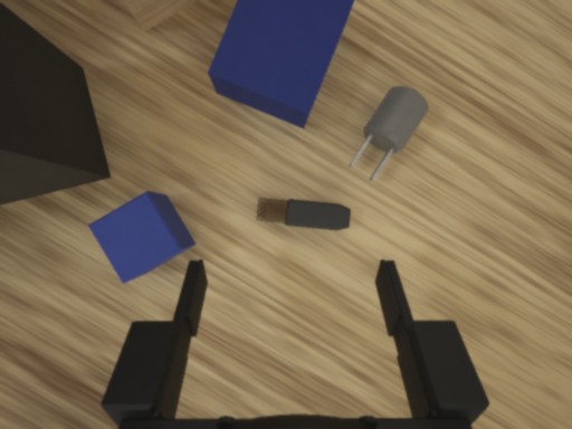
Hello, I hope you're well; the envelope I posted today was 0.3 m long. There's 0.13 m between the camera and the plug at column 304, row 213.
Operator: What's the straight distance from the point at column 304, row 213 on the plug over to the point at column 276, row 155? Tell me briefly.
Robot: It comes to 0.028 m.
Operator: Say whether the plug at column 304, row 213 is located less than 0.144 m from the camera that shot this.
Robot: yes
